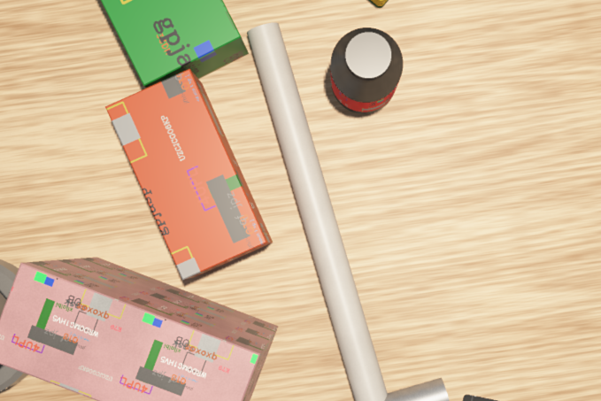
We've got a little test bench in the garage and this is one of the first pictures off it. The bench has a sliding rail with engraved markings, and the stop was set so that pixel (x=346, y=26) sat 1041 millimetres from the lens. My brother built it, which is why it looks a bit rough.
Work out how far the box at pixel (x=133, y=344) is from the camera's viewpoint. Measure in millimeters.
The range from the camera to the box at pixel (x=133, y=344) is 784 millimetres.
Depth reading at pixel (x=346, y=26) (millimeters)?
Pixel (x=346, y=26) has a depth from the camera of 1041 millimetres.
